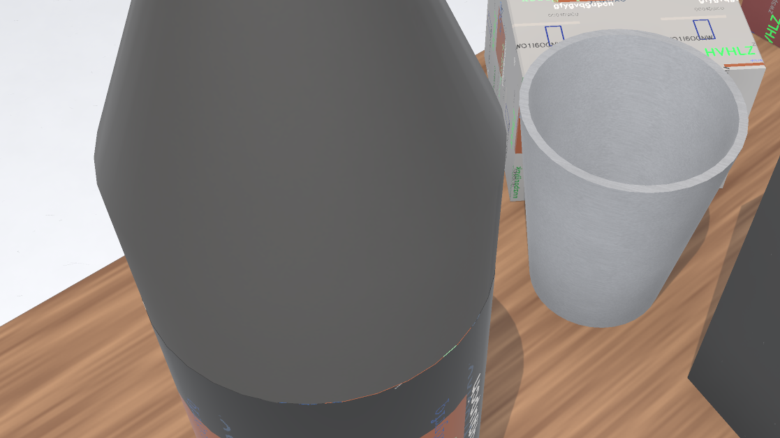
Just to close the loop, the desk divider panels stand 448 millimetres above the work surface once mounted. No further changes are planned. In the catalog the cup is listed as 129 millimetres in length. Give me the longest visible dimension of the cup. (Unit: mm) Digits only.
129

